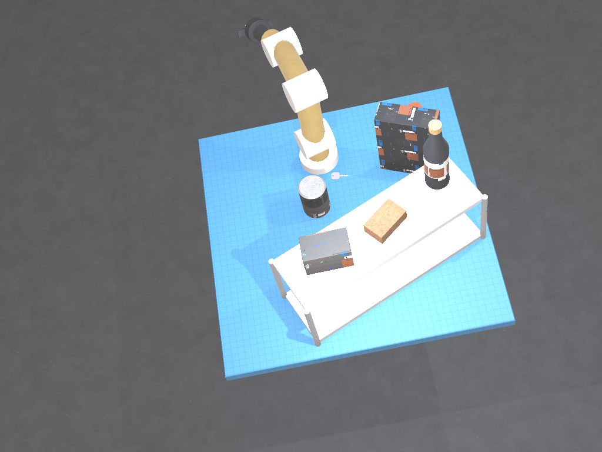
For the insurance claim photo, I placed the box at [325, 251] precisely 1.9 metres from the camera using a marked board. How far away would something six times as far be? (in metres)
11.4

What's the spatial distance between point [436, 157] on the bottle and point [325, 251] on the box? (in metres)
0.29

